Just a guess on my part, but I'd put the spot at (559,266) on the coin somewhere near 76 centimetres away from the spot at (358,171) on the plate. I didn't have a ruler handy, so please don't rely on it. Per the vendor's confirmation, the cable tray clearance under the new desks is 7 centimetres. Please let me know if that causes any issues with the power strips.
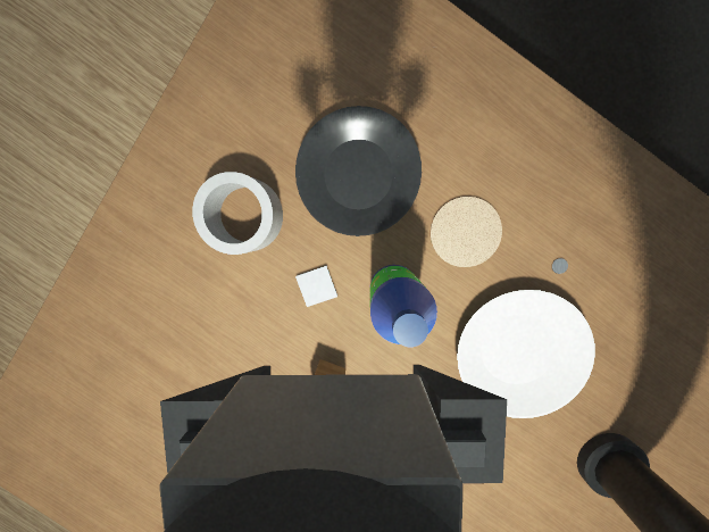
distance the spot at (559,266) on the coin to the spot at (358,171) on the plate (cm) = 31
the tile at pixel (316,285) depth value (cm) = 45
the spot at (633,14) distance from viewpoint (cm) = 44
